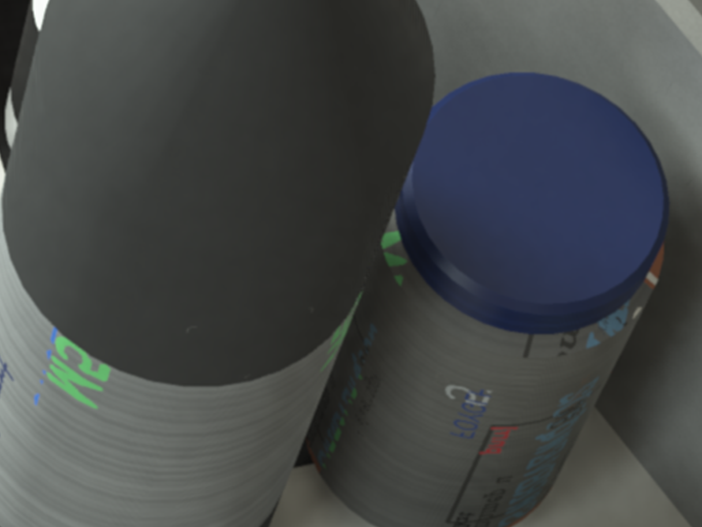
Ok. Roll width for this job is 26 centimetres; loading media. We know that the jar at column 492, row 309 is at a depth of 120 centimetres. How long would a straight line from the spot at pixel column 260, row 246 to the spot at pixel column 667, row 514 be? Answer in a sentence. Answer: Between the spot at pixel column 260, row 246 and the spot at pixel column 667, row 514, the distance is 28 centimetres.
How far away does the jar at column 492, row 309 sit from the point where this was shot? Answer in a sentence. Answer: The distance from the camera to the jar at column 492, row 309 is 120 centimetres.
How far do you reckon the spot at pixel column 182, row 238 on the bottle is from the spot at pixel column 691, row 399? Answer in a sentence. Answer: The spot at pixel column 182, row 238 on the bottle and the spot at pixel column 691, row 399 are 25 centimetres apart.
